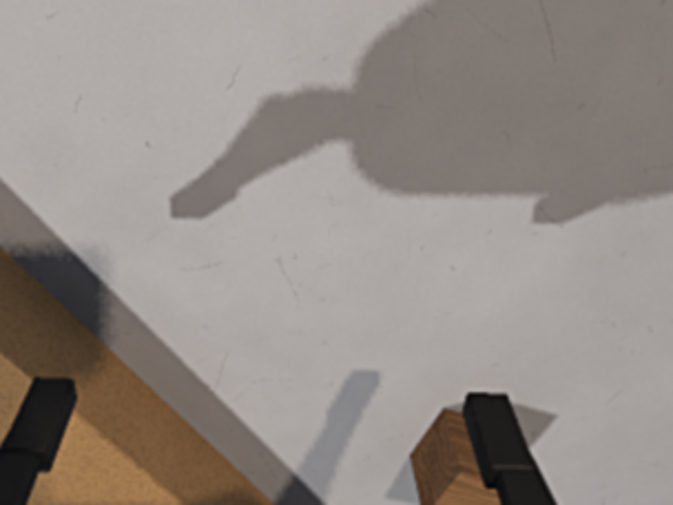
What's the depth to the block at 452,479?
About 236 mm.
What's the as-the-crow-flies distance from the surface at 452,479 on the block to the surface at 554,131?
About 120 mm.
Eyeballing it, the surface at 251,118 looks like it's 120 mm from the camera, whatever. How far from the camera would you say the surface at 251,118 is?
About 188 mm.
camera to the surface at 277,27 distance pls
About 175 mm.
